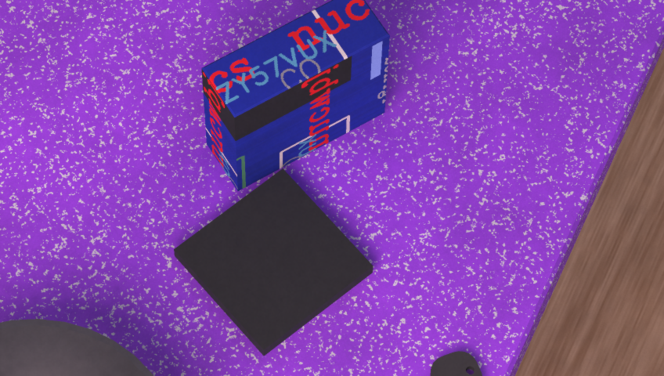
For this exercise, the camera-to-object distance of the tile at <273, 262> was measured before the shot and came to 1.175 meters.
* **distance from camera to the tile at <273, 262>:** 1.175 meters
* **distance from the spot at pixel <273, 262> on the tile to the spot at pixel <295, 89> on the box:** 0.084 meters
